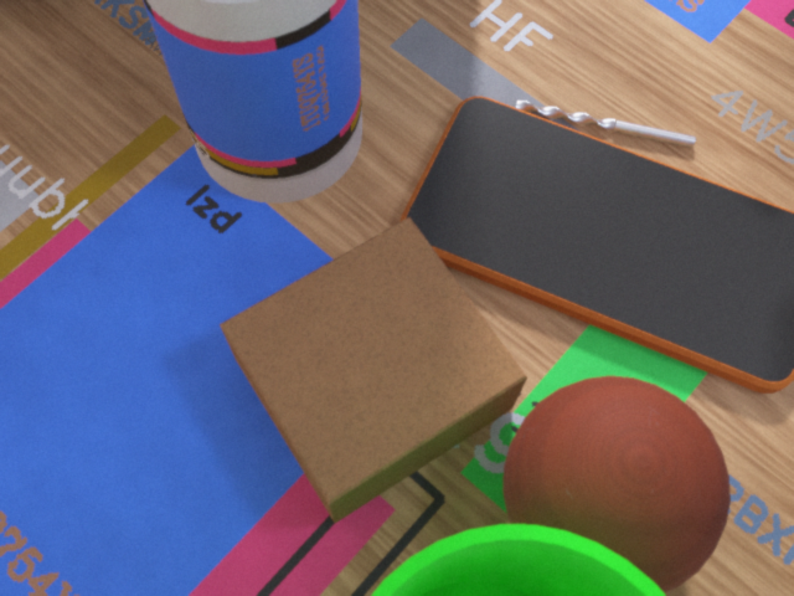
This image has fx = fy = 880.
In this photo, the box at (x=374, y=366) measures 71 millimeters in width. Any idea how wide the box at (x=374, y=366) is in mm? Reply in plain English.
71 millimeters wide.
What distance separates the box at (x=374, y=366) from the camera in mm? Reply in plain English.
Depth: 267 millimeters.
